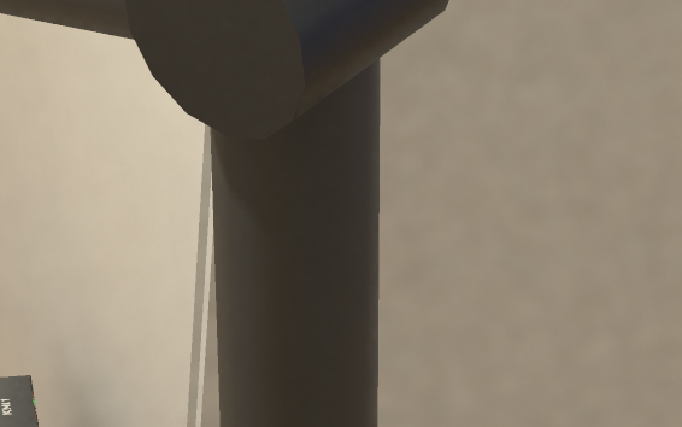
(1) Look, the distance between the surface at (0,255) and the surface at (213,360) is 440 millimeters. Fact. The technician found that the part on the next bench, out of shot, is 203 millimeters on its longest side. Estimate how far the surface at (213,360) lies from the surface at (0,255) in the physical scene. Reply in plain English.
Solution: I'll go with the given 440 millimeters.
